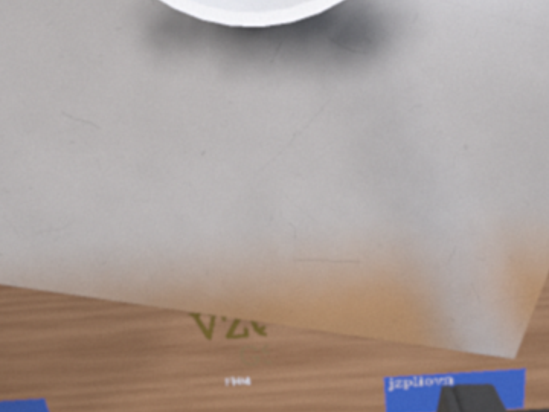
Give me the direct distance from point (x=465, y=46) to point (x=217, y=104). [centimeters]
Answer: I get 8.9 cm.
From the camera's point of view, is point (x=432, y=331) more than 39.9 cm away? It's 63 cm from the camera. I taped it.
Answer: Yep.
